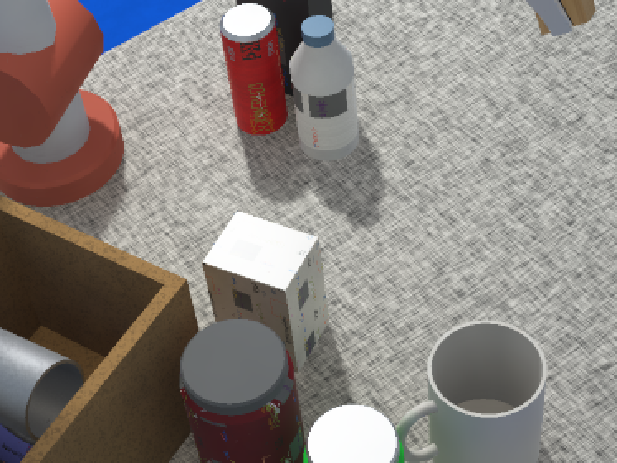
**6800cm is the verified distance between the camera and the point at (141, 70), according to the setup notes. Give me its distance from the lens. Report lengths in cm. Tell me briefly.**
6800cm can't be right. It looks like about 149.1cm.

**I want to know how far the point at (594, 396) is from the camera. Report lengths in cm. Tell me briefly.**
The camera is 118.4cm from the point at (594, 396).

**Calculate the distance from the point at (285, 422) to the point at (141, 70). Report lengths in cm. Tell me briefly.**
approx 54.6cm

